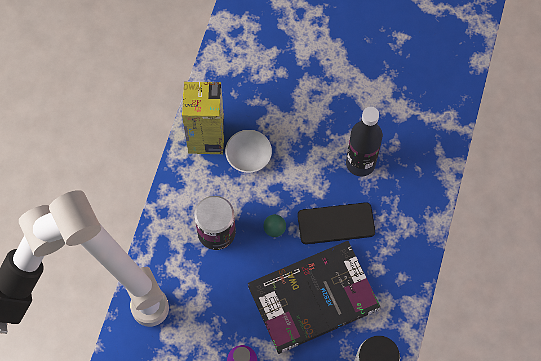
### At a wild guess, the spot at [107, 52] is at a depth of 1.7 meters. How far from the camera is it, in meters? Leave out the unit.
3.35

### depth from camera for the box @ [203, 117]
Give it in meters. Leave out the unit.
2.09

